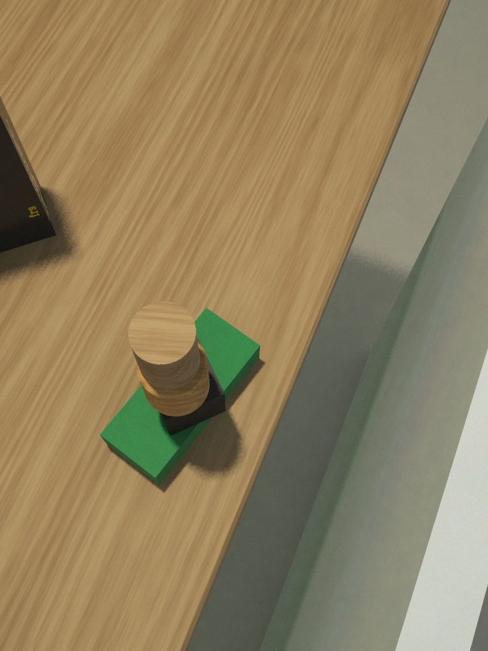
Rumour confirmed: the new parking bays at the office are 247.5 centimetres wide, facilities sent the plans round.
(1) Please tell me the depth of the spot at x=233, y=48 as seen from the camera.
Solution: approximately 48.2 centimetres
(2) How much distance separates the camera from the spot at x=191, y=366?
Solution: approximately 29.7 centimetres
